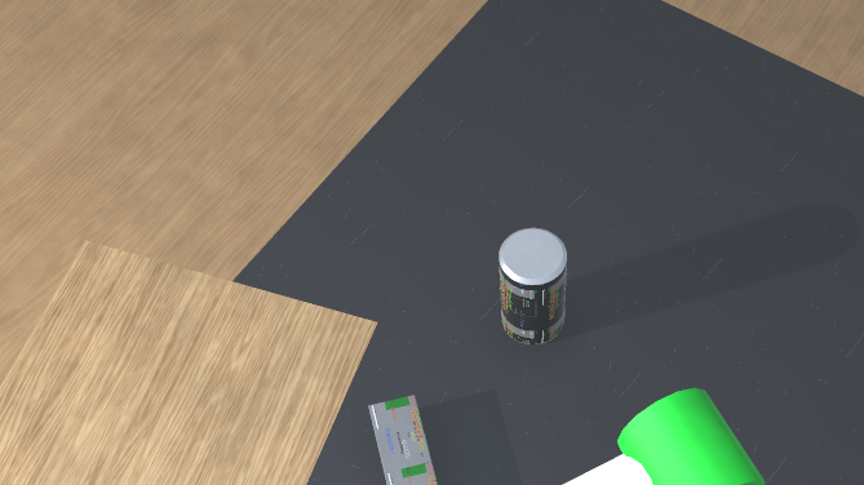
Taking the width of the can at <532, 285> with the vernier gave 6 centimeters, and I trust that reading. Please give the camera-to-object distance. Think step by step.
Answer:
True size: about 6.0 cm (from the question)
Opposite edges: (500, 286), (565, 286)
Apparent size = 565 - 500 = 65 px
Focal length: about 1270 px
Depth = focal length * true size / apparent size = 1270 * 6.0 / 65 = 117.2 cm
